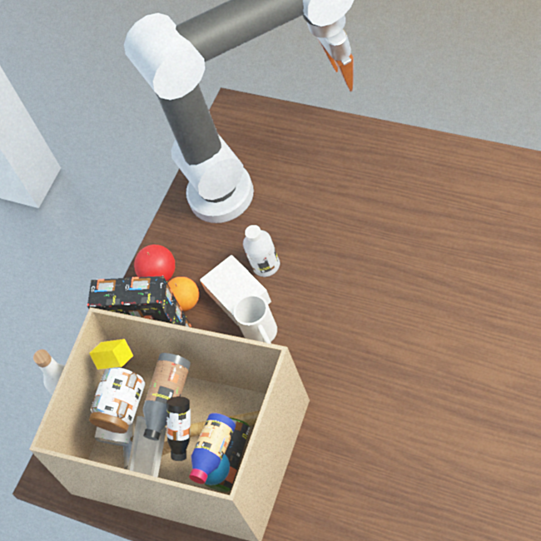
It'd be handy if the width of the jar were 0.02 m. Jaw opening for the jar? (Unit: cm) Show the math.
Distance from the camera ≈ 233.4 cm
Edges: (96, 393), (137, 407)
Size in the image = sqrt((137 - 96)^2 + (407 - 393)^2) = 43 px
Focal length ≈ 1260 px
Actual size = distance from the camera * size in the image / focal length = 233.4 * 43 / 1260 = 8.0 cm
